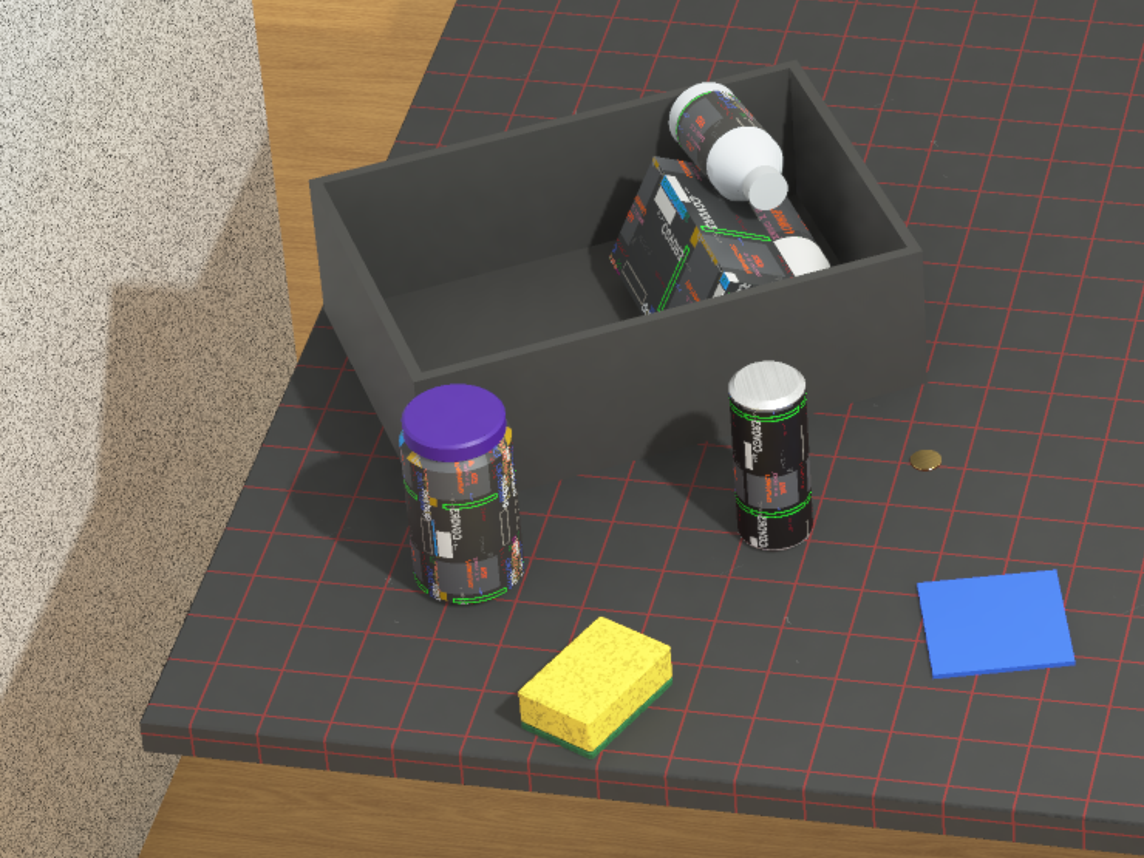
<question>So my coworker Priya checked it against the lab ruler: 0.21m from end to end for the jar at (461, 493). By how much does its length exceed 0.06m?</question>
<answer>0.15m</answer>
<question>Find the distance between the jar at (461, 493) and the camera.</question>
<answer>5.11m</answer>
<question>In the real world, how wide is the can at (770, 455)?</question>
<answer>0.07m</answer>
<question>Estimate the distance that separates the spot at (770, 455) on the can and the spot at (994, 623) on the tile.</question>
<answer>0.26m</answer>
